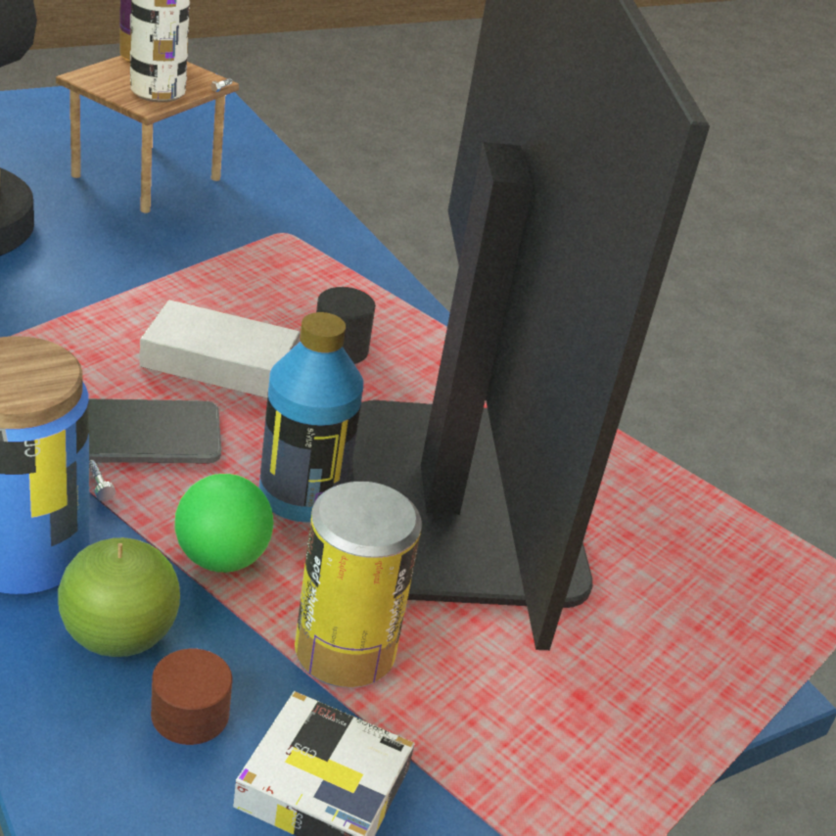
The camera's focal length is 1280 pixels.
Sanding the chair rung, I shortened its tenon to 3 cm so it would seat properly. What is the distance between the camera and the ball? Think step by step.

Physical span ≈ 6.4 cm
Endpoints: (175, 523), (272, 523)
Span in the image = 272 - 175 = 97 px
Distance = focal length × physical span / span in the image = 1280 × 6.4 / 97 = 84.5 cm
